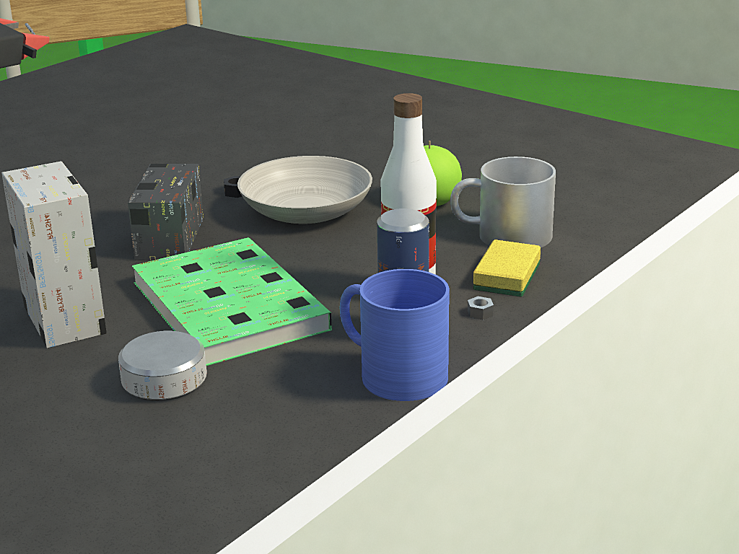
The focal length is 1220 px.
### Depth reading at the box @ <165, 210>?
1439 millimeters.

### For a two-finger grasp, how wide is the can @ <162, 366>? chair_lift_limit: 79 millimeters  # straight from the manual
83 millimeters.

